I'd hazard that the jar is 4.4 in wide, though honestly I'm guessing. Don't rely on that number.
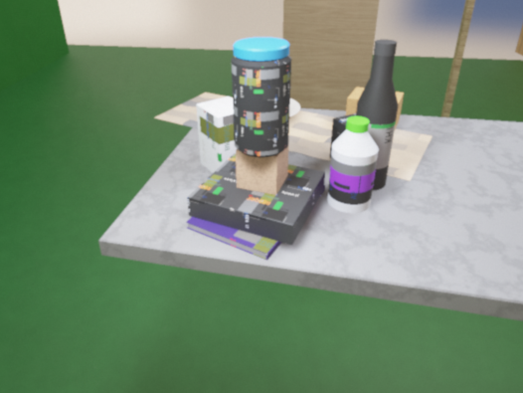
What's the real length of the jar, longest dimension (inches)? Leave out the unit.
6
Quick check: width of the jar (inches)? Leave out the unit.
2.8
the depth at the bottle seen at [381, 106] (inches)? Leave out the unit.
24
